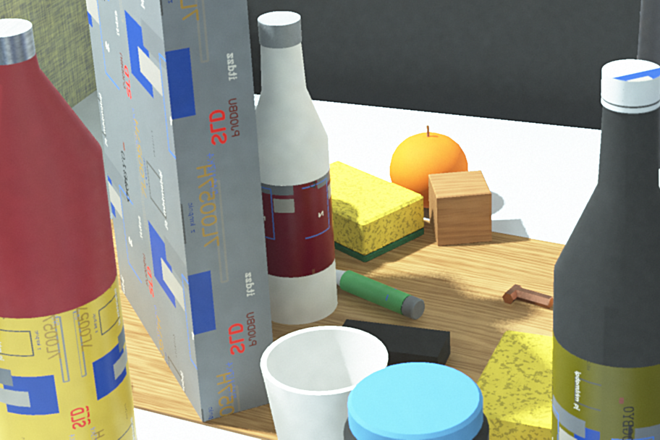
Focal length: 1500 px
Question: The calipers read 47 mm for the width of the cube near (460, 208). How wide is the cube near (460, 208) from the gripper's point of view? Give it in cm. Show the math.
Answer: Physical span = 4.7 cm (your figure)
No estimate is needed, so the answer is 4.7 cm.
